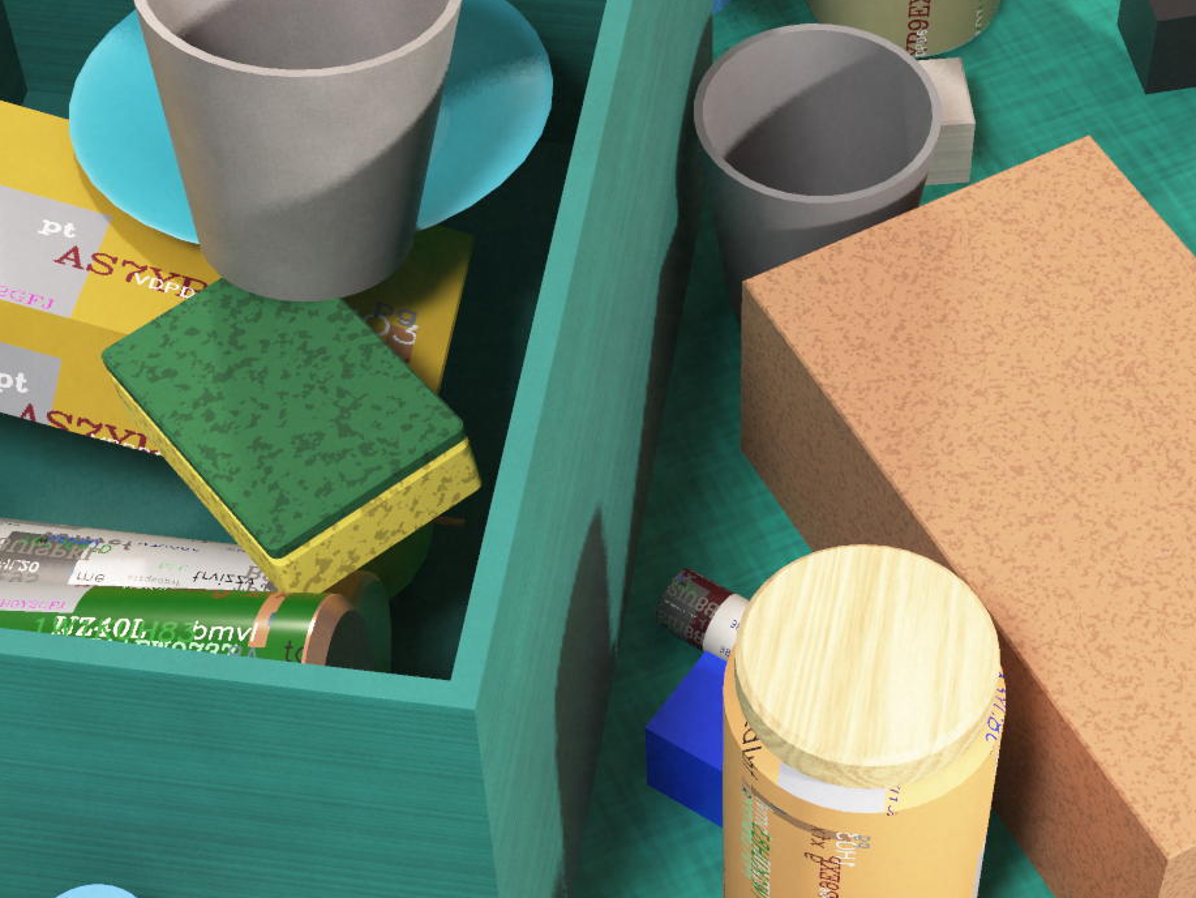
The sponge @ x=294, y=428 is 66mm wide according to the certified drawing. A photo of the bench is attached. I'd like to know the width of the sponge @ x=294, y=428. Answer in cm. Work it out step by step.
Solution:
True size = 6.6 cm, as given
So the width is 6.6 cm.
